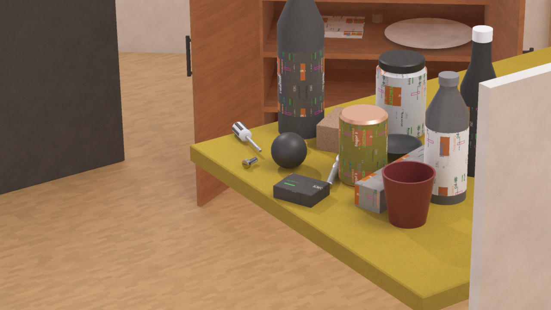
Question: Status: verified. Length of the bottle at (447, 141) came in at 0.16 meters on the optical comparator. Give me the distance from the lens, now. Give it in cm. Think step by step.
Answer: Physical size = 16.0 cm (your figure)
Edge pixels: (444, 205), (449, 71)
Size in the image = √((449 − 444)² + (205 − 71)²) = 134 px
Focal length ≈ 1510 px
Depth = focal length × physical size ÷ size in the image = 1510 × 16.0 ÷ 134 = 180.3 cm
